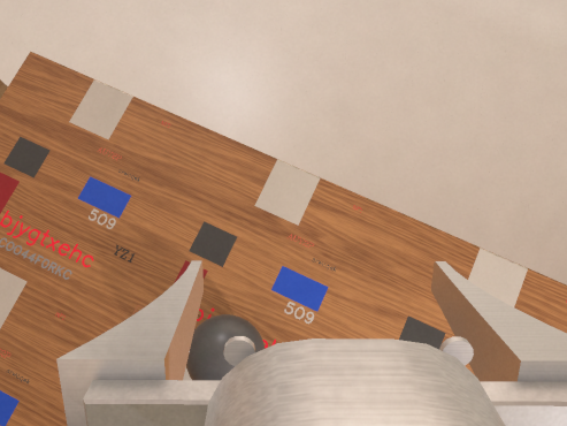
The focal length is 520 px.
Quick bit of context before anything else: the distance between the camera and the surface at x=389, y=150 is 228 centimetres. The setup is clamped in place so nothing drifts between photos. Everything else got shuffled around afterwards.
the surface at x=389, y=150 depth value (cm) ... 228
